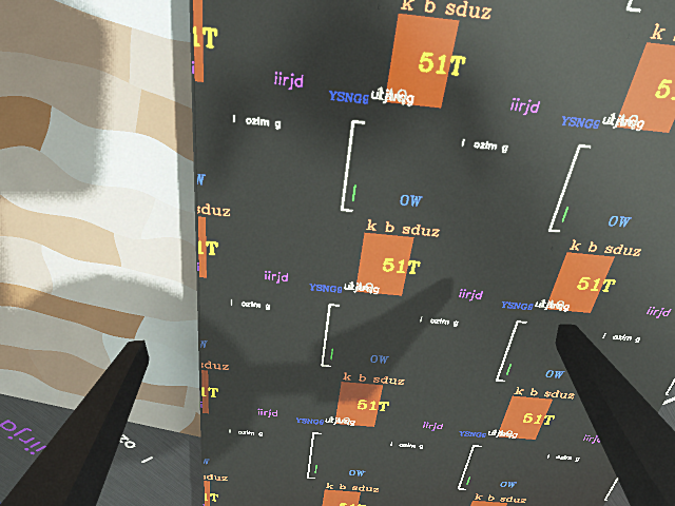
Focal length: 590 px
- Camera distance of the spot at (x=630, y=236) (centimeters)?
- About 15.1 centimetres
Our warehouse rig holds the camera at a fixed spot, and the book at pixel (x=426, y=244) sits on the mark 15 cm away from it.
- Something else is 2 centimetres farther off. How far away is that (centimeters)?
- 17 centimetres
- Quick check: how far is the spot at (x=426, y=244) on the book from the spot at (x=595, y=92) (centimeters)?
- About 5.2 centimetres
